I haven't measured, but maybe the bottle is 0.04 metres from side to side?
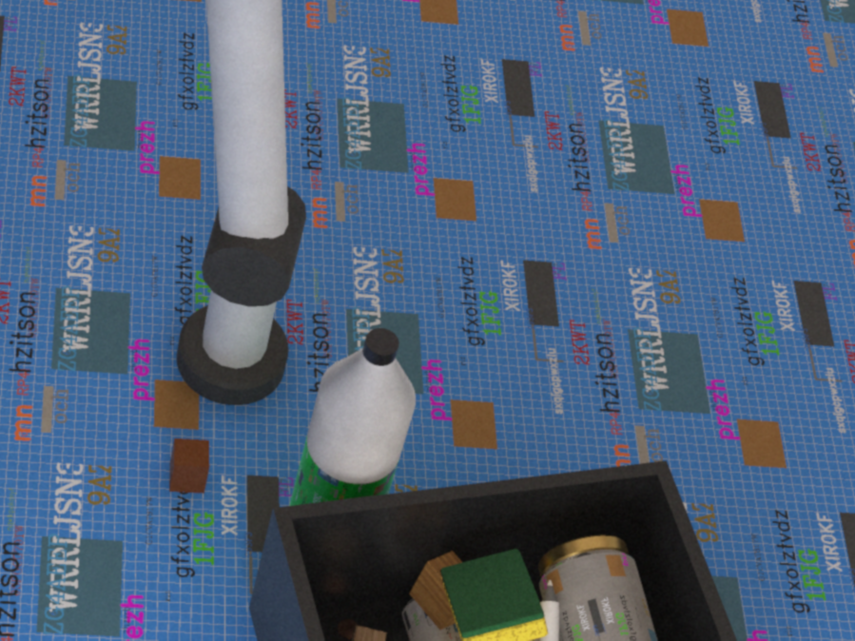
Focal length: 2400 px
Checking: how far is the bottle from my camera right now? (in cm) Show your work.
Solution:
Actual size ≈ 8.6 cm
Edges: (313, 411), (406, 434)
Apparent size = √((406 - 313)² + (434 - 411)²) = 96 px
Distance from the camera = focal length · actual size / apparent size = 2400 · 8.6 / 96 = 215.0 cm
